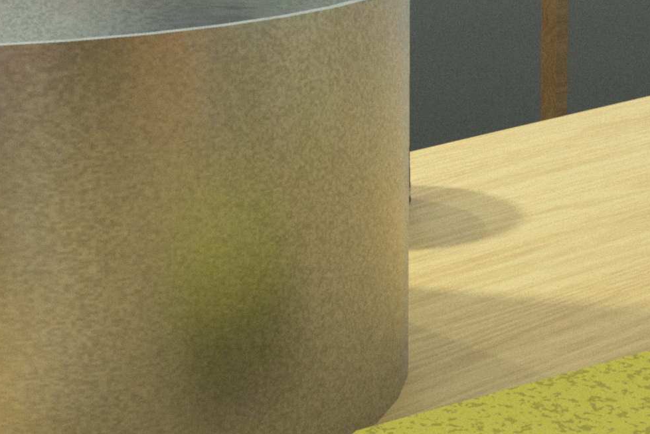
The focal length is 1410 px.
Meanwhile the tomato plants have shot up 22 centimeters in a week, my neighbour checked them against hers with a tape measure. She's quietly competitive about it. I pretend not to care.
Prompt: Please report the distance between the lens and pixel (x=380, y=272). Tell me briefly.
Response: 37.3 centimeters.

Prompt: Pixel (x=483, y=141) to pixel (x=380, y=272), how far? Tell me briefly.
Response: Just about 32.5 centimeters.

